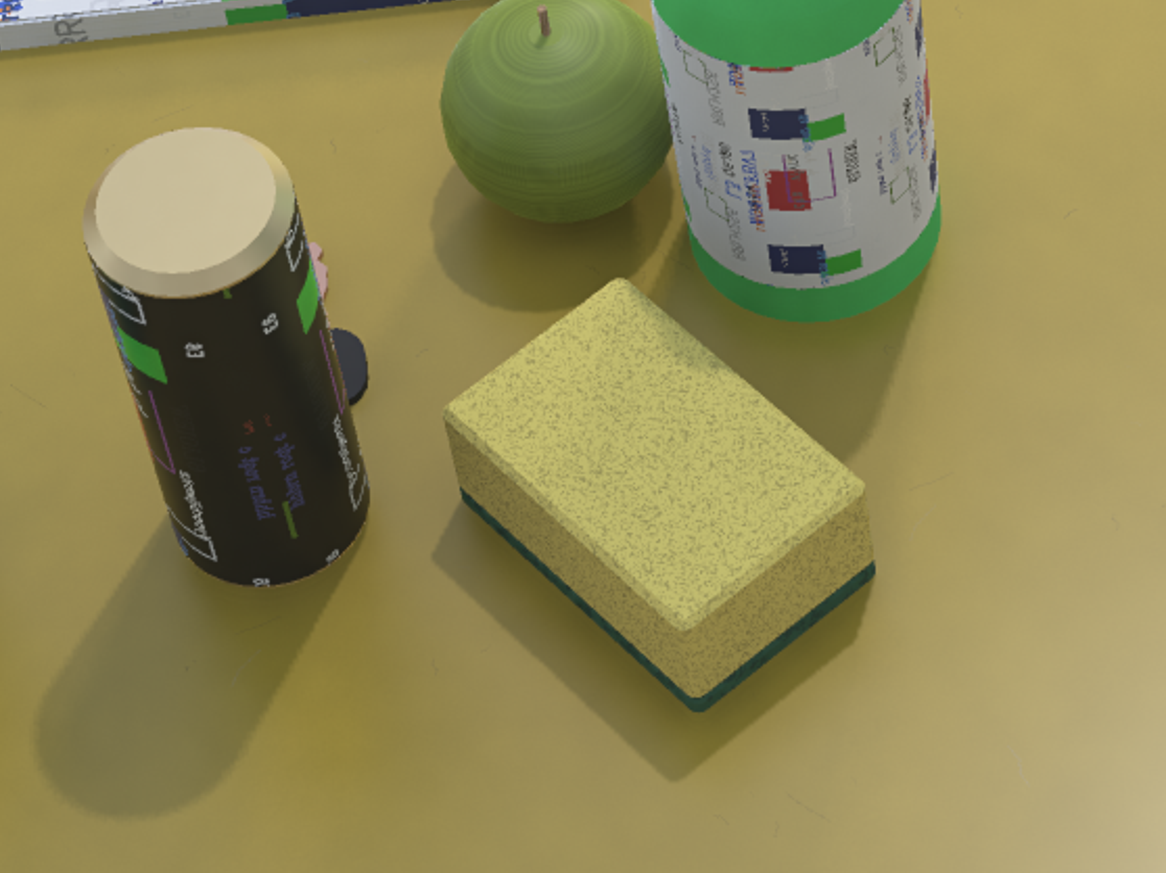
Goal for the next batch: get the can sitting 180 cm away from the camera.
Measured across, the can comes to 5 cm.
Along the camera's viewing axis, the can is 126 cm out.
